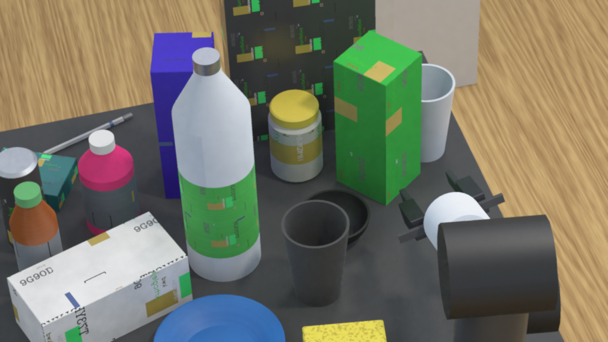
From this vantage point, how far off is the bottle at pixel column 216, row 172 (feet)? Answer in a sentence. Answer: The bottle at pixel column 216, row 172 sits 6.4 ft from the camera.
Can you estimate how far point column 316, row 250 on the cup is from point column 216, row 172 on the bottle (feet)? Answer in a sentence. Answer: Measured point to point, point column 216, row 172 on the bottle and point column 316, row 250 on the cup are 0.5 ft apart.
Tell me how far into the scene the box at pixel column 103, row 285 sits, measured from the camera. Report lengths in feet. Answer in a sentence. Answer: The camera is separated from the box at pixel column 103, row 285 by 6.5 ft.
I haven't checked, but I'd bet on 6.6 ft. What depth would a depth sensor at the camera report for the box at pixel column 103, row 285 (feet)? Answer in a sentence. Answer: The depth of the box at pixel column 103, row 285 is 6.5 ft.
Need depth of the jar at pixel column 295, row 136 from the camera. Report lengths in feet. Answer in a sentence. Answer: Relative to the camera, the jar at pixel column 295, row 136 sits at a depth of 7 ft.
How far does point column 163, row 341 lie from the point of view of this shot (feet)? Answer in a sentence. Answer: Measured from the camera, point column 163, row 341 is 6.5 ft away.
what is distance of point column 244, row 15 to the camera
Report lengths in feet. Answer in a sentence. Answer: Measured from the camera, point column 244, row 15 is 6.9 ft away.
